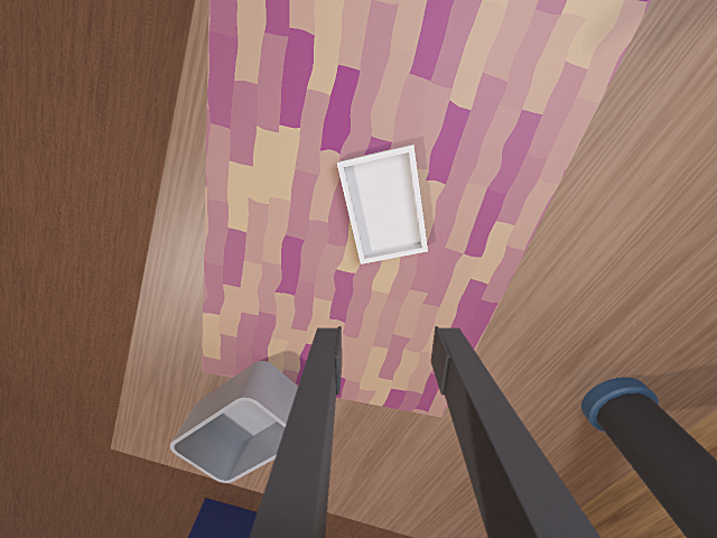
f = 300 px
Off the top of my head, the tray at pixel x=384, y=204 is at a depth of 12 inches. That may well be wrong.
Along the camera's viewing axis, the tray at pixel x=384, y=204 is 13 inches out.
